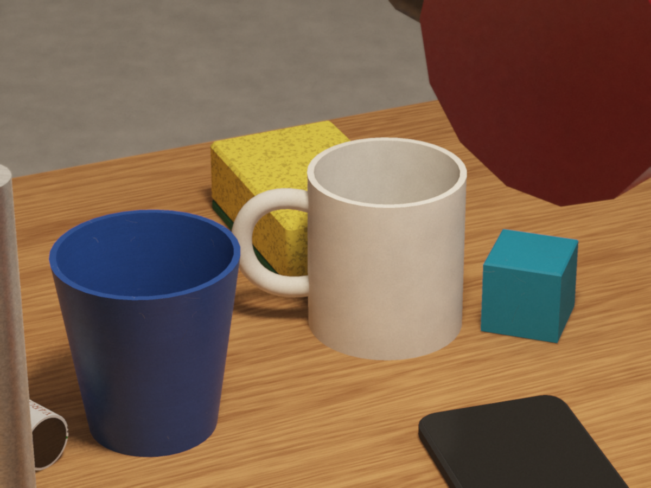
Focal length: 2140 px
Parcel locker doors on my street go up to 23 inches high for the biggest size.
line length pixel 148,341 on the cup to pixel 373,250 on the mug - 5 inches
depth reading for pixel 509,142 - 20 inches
